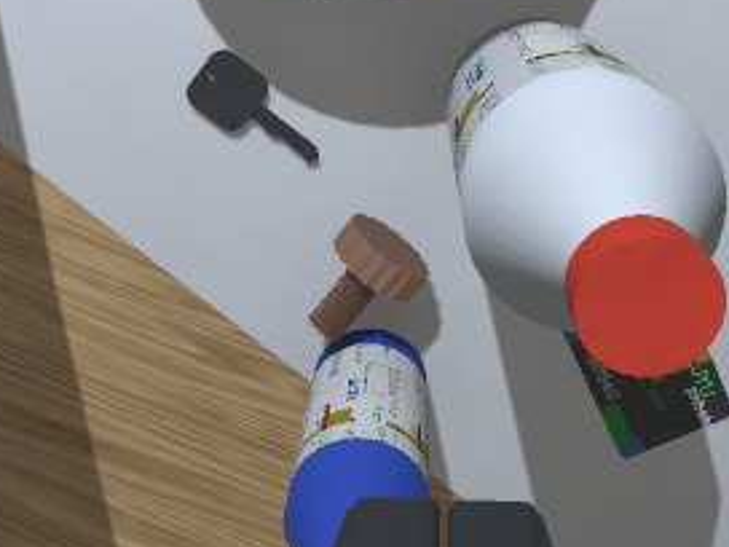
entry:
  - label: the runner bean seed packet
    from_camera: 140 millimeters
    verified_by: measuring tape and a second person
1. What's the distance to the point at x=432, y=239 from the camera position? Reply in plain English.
It's 384 millimeters away.
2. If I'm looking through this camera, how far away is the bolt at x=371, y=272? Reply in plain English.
350 millimeters or so.
